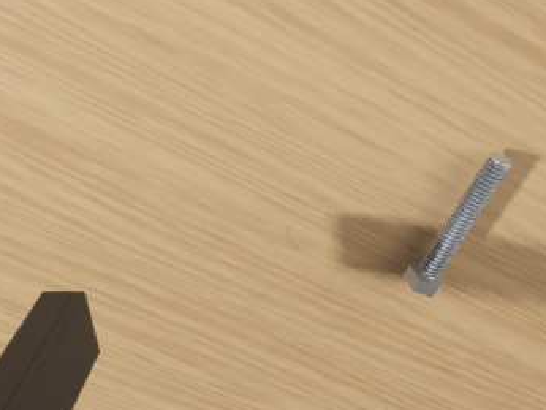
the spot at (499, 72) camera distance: 0.13 metres.
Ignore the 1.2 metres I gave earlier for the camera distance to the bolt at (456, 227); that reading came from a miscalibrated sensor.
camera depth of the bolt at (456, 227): 0.15 metres.
